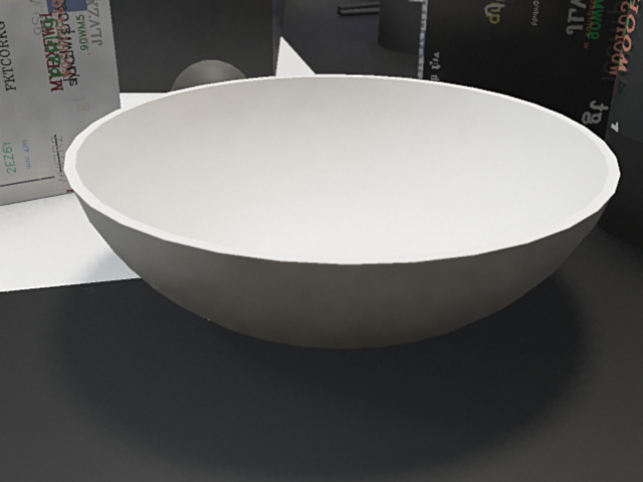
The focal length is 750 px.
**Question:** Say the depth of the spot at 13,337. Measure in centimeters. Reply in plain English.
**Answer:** Roughly 22.7 centimeters.

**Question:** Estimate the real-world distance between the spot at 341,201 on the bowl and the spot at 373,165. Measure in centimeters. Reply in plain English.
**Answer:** About 2.1 centimeters.

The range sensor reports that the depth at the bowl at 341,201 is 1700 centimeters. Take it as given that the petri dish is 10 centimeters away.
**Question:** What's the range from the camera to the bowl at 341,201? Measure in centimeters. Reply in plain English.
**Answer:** It looks closer to 29.8 centimeters, so I'd double-check that 1700 centimeters.

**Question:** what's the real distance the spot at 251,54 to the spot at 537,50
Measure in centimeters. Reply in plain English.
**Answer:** approx 18 centimeters

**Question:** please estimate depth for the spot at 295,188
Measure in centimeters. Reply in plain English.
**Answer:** The depth is 30 centimeters.

